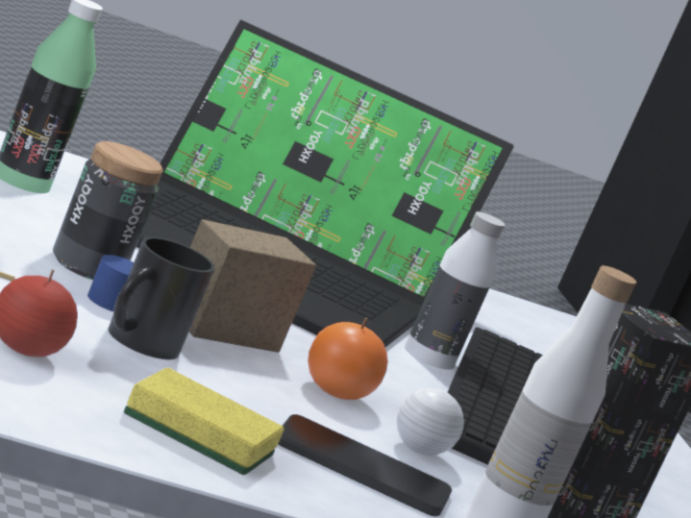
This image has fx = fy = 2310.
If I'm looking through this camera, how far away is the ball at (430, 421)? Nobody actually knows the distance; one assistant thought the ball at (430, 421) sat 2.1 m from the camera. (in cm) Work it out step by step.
Physical span: about 5.5 cm
Endpoints: (397, 421), (462, 421)
Span in pixels = 462 - 397 = 65 px
Distance from the camera = focal length * physical span / span in pixels = 2310 * 5.5 / 65 = 195.5 cm
